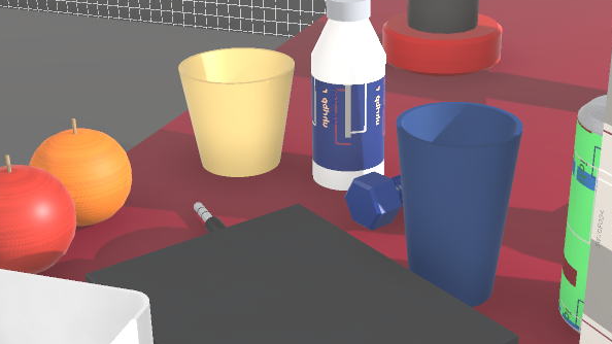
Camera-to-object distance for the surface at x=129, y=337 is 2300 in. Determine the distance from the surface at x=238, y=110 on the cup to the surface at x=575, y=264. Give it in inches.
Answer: 10.8 in
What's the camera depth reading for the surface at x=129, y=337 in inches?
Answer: 2300 in can't be right. It looks like about 16.1 in.
